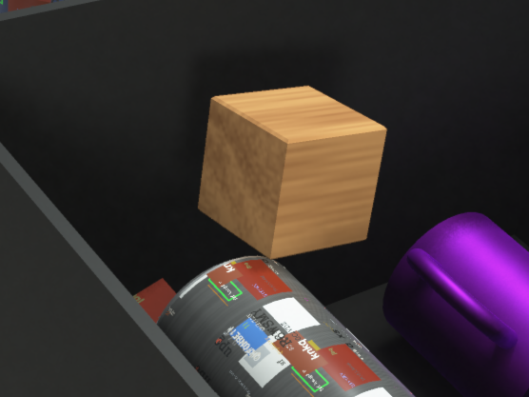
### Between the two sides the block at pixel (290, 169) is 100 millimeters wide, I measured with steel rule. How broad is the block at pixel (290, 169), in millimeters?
100 millimeters

